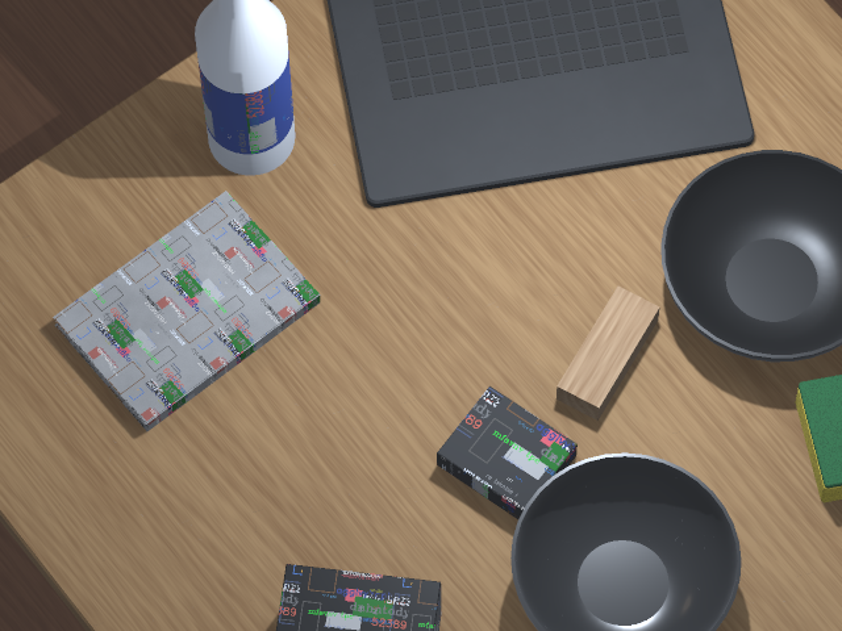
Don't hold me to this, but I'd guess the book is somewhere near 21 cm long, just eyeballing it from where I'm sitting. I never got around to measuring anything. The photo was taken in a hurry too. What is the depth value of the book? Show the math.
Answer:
Actual span ≈ 18.9 cm
Opposite edges: (99, 375), (273, 244)
Span in the image = sqrt((273 - 99)^2 + (375 - 244)^2) = 218 px
Focal length ≈ 3690 px
Distance from the camera = focal length * actual span / span in the image = 3690 * 18.9 / 218 = 319.9 cm
